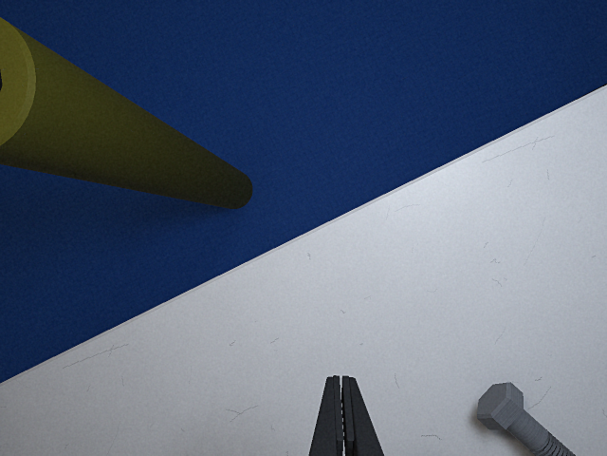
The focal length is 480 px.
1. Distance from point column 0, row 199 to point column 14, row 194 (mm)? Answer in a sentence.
Measured point to point, point column 14, row 194 and point column 0, row 199 are 37 mm apart.
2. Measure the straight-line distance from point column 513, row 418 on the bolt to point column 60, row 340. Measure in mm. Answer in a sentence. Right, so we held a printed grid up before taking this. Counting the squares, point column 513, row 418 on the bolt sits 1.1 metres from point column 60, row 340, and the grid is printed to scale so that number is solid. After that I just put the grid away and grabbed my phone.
The segment joining point column 513, row 418 on the bolt and point column 60, row 340 has a length of 1100 mm.
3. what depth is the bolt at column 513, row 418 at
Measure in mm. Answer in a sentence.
The bolt at column 513, row 418 sits 260 mm from the camera.
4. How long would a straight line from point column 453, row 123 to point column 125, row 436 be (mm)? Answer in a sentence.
Taking depth into account, point column 453, row 123 and point column 125, row 436 are 954 mm apart.
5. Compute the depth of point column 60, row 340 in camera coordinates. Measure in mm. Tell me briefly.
Point column 60, row 340 sits 1108 mm from the camera.
